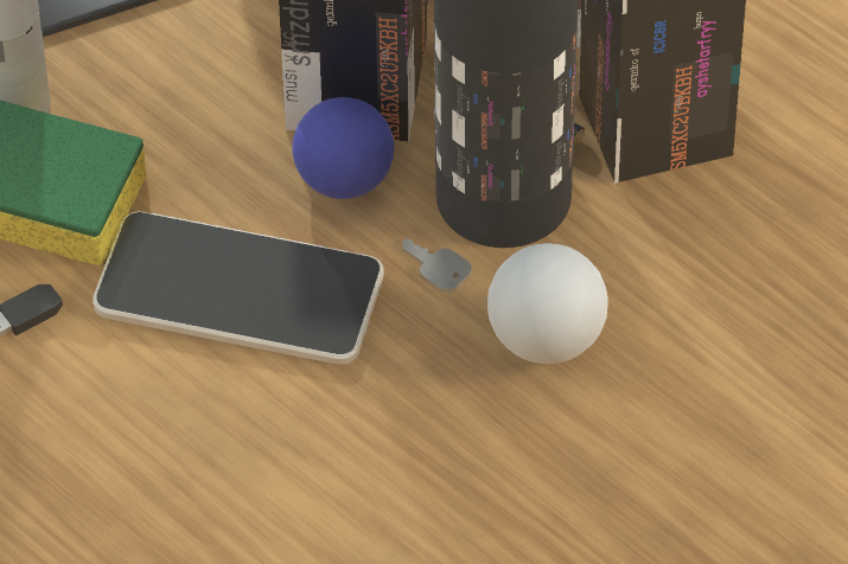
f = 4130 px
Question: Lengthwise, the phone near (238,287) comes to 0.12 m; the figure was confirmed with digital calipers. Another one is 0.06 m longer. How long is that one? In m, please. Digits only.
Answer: 0.18

